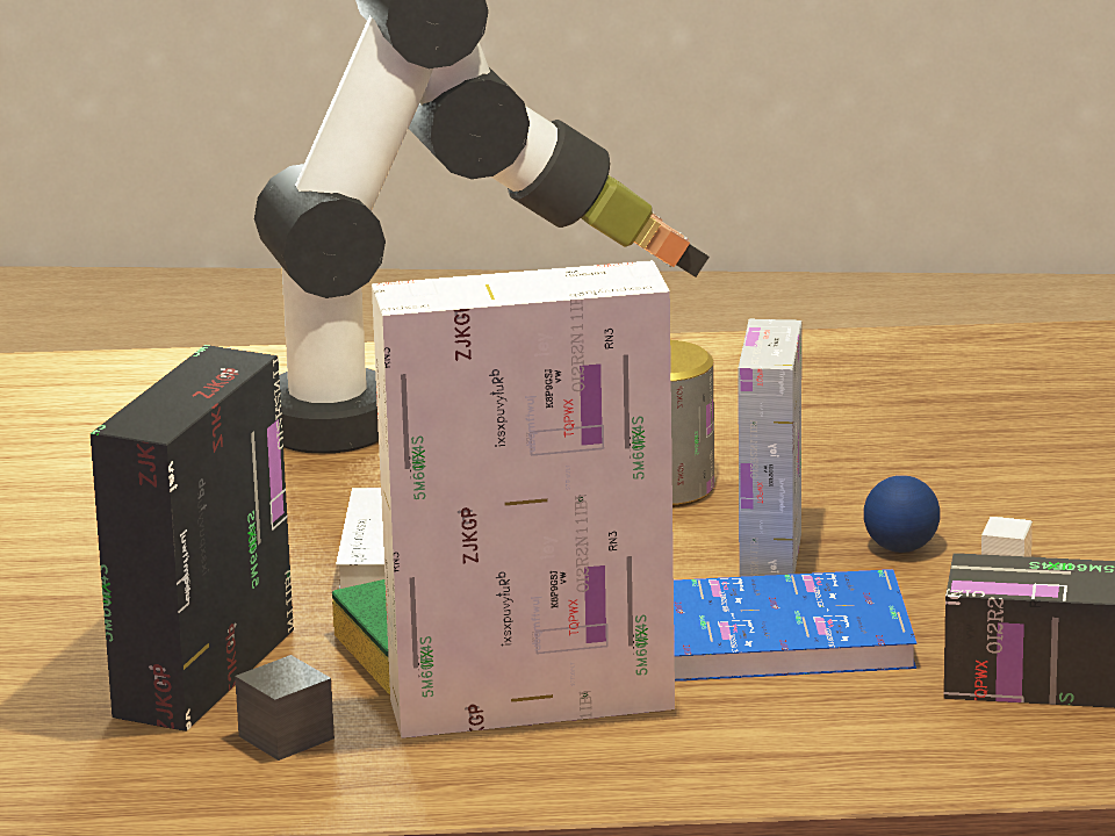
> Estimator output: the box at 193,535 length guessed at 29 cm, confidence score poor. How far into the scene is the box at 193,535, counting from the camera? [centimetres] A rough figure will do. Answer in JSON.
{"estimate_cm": 260}
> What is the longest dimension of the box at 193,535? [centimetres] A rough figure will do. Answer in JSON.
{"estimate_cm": 24}
